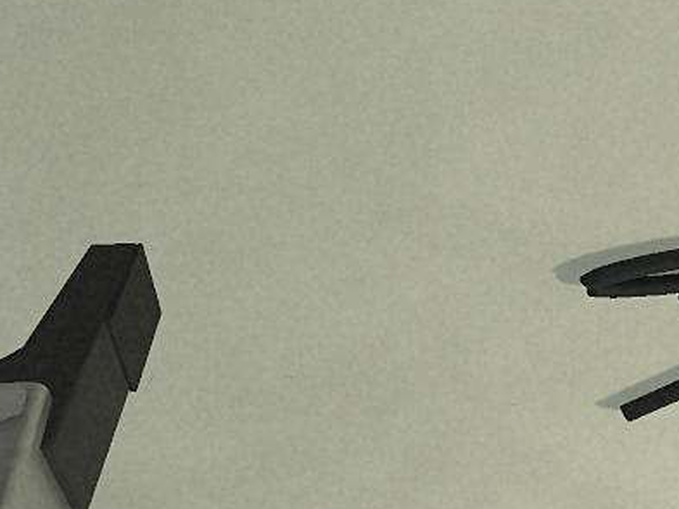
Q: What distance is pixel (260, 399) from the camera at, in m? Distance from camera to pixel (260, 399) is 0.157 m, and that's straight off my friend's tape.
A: 0.157 m.
